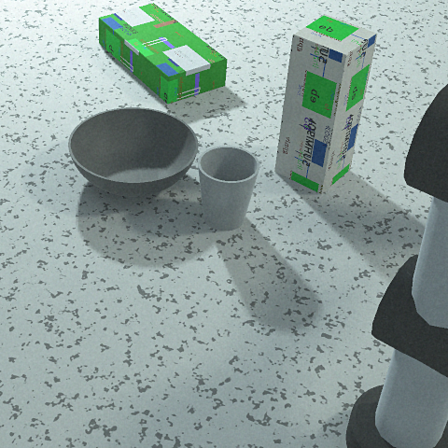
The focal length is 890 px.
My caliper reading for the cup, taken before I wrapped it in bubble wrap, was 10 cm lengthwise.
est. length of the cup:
10 cm
